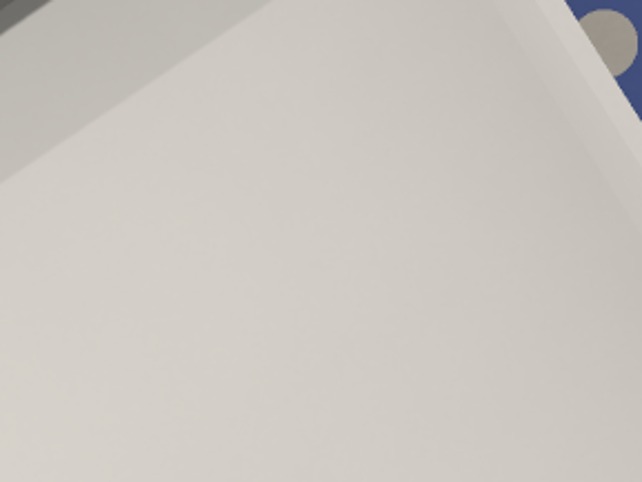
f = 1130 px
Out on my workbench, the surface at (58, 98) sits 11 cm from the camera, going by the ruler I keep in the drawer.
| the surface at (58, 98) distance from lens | 11 cm |
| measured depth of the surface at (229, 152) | 10.8 cm |
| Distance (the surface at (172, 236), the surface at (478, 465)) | 3.6 cm |
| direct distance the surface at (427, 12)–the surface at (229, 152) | 2.2 cm |
